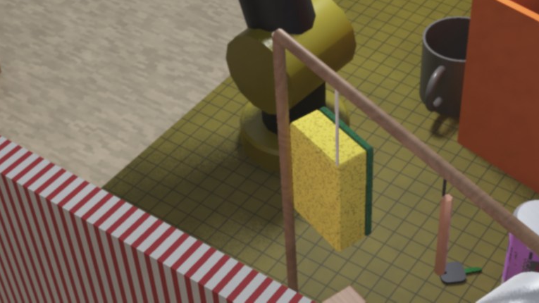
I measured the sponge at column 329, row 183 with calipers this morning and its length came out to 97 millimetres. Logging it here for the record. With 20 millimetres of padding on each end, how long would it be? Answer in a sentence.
It works out to 137 millimetres.

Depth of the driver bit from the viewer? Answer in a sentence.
The camera is separated from the driver bit by 532 millimetres.

